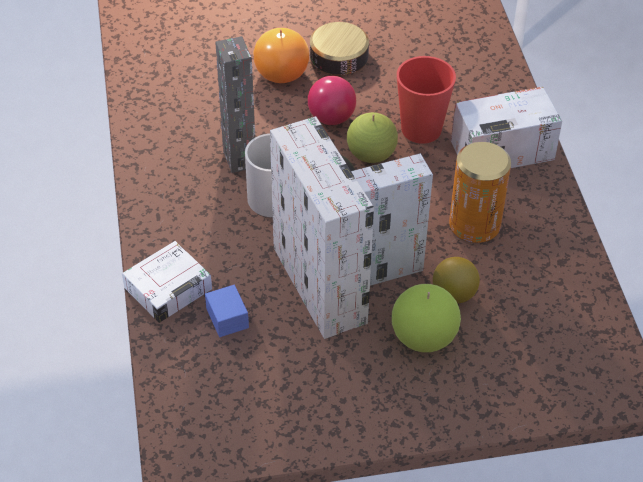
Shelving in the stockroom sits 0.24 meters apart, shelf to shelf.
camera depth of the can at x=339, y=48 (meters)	1.84
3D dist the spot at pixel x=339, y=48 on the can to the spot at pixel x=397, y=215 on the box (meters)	0.41
